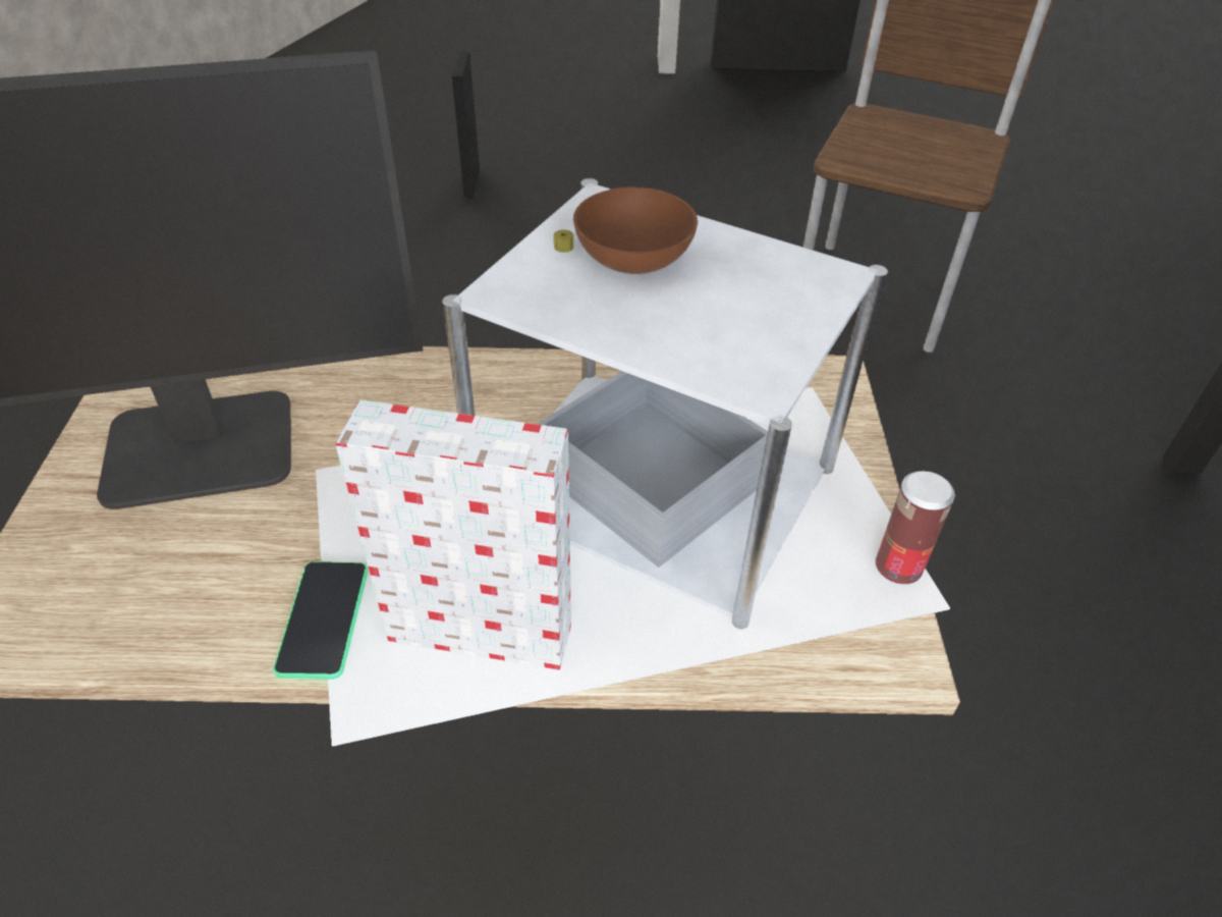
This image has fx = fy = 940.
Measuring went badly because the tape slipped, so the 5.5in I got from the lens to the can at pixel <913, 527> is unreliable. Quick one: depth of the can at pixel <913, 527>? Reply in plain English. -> Roughly 38.2in.
